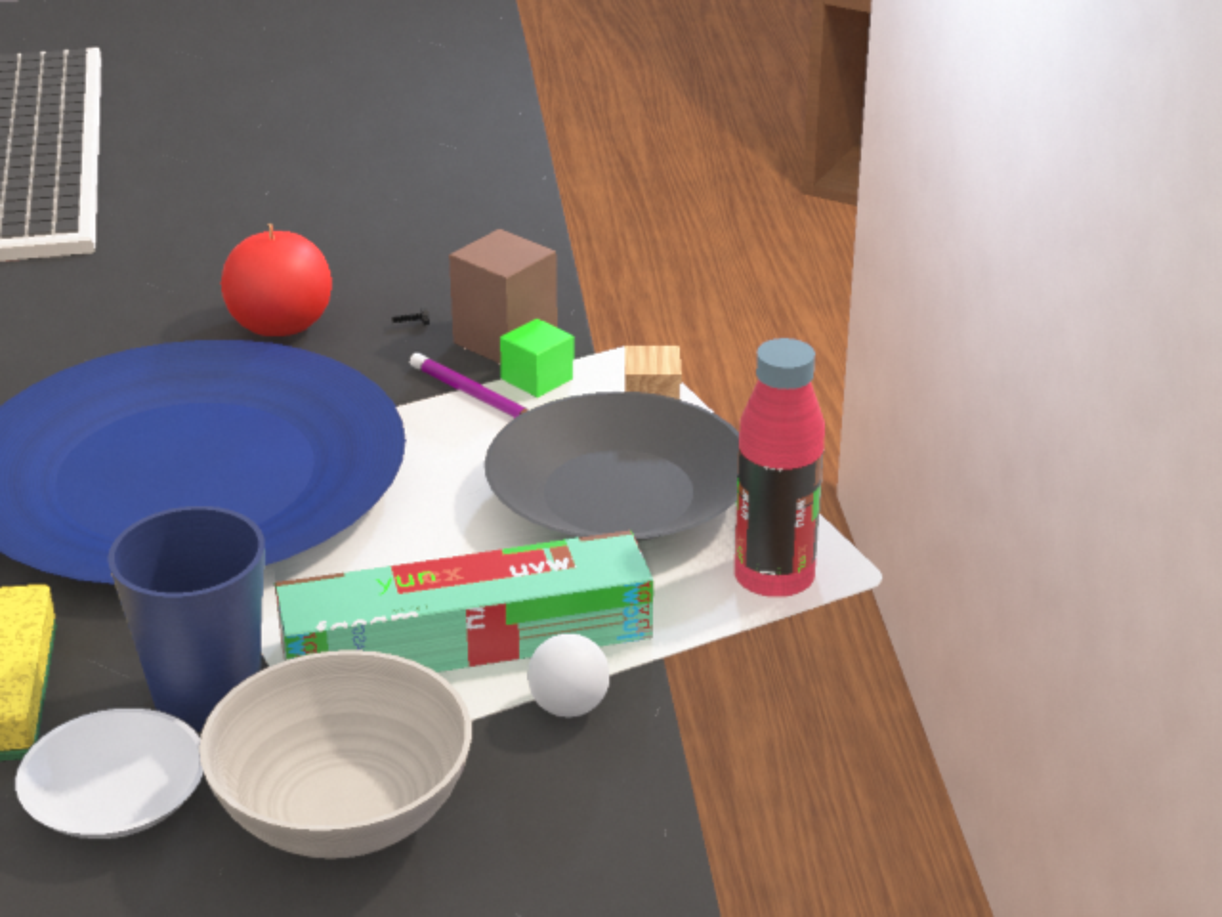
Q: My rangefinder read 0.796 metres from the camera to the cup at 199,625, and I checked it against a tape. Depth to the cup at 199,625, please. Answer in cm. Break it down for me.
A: Depth = 79.6 cm (your figure)
Answer: 79.6 cm
